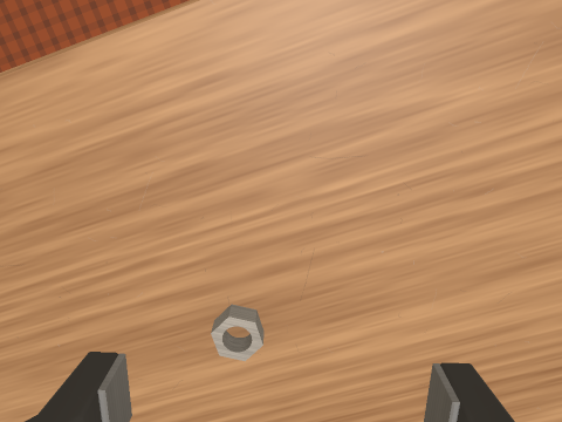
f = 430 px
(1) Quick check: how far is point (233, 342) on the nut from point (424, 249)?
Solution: roughly 11.9 cm
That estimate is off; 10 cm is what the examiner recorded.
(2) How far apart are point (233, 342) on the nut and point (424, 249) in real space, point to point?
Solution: Using the given value, 10 cm.
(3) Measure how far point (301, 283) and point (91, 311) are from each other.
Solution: 10.3 cm
